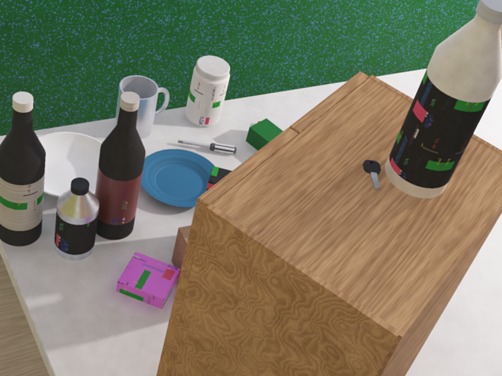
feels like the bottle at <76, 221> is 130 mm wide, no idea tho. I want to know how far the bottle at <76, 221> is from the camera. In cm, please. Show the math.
Actual size ≈ 6.7 cm
Opposite edges: (56, 217), (97, 220)
Size in pixels = √((97 − 56)² + (220 − 217)²) = 41 px
Focal length ≈ 830 px
Depth = focal length × actual size ÷ size in pixels = 830 × 6.7 ÷ 41 = 135.6 cm
